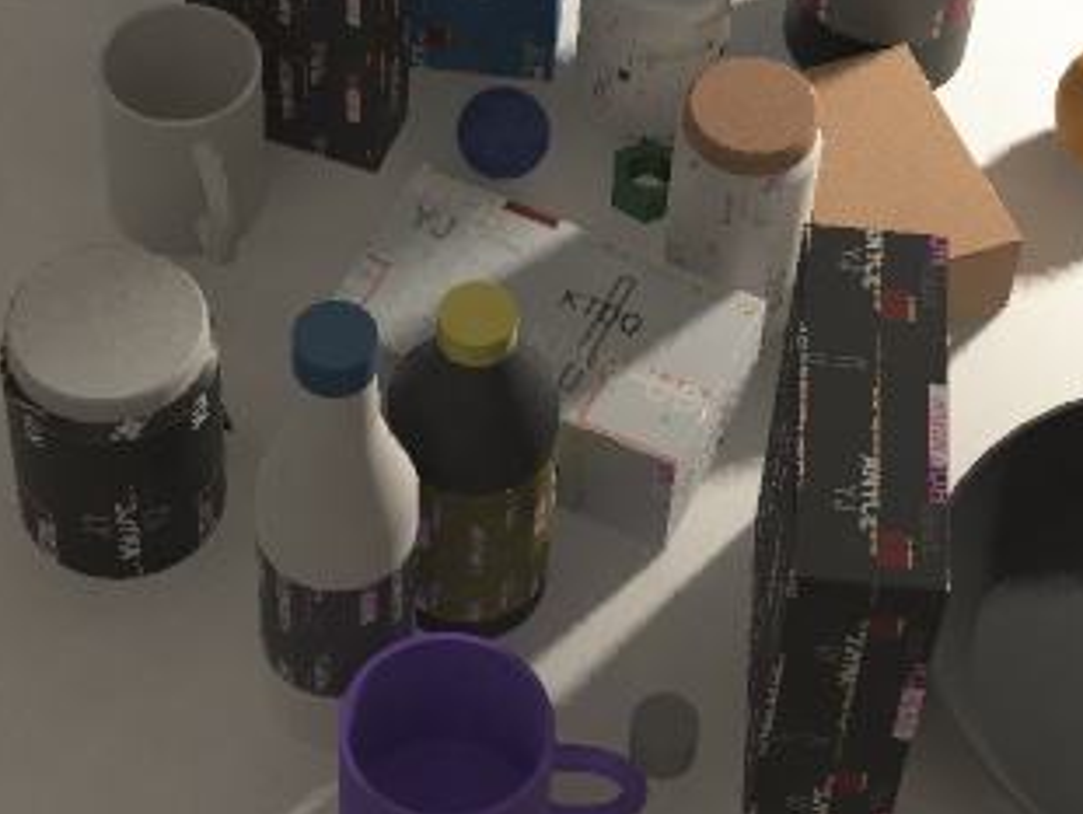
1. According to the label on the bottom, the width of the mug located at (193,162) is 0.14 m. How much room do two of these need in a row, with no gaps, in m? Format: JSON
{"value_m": 0.28}
